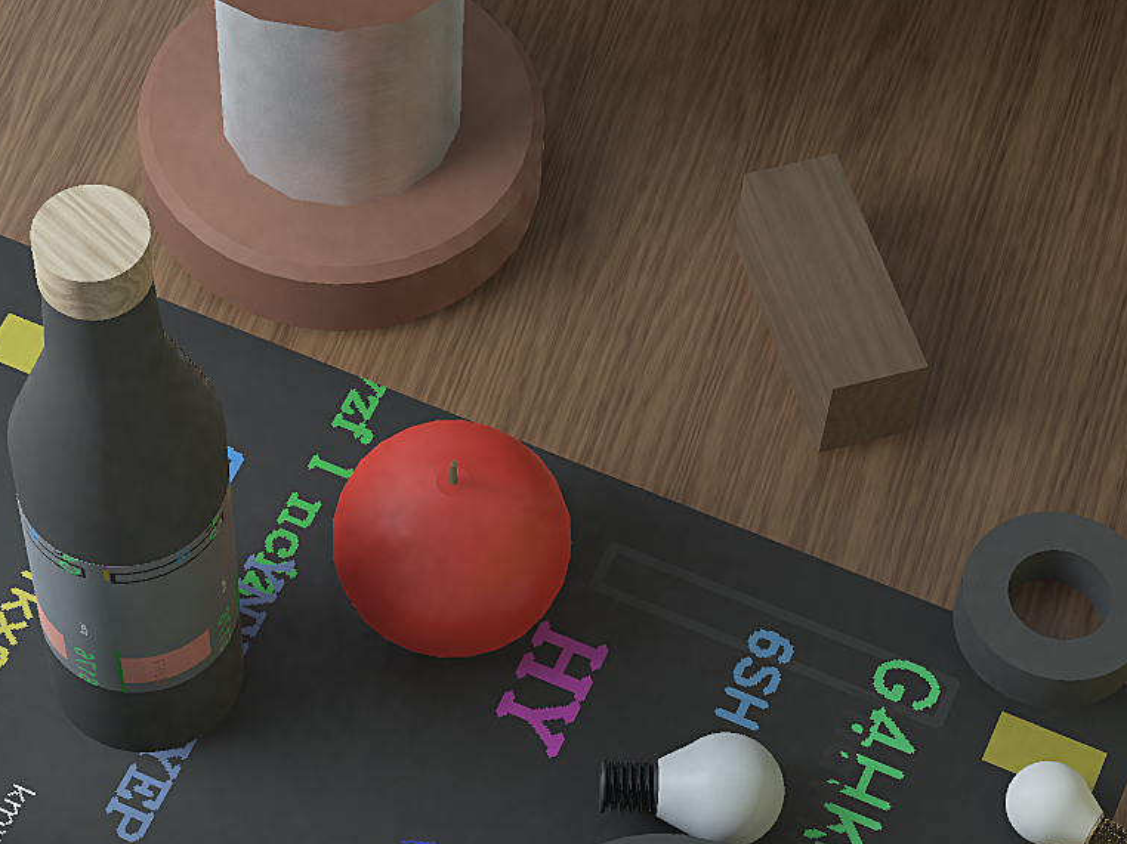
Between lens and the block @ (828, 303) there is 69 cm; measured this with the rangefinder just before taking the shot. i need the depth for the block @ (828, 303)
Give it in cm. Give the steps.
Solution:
Distance ≈ 69.0 cm (as stated)
There's nothing to calculate: the depth is 69.0 cm.
